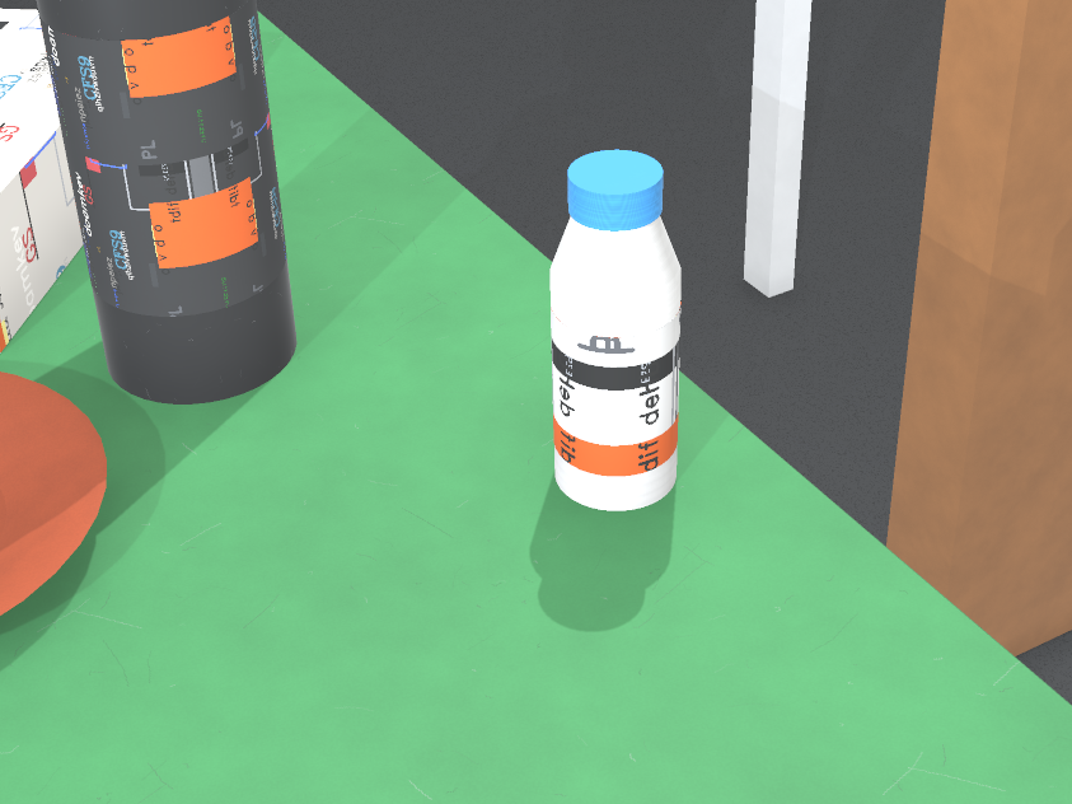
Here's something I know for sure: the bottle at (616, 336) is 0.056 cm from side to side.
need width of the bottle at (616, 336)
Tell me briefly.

0.056 cm can't be right. It looks like about 4.2 cm.

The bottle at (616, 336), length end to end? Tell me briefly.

I make the bottle at (616, 336) about 12.5 cm.

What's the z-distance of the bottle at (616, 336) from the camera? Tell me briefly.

Its depth is about 55.2 cm.

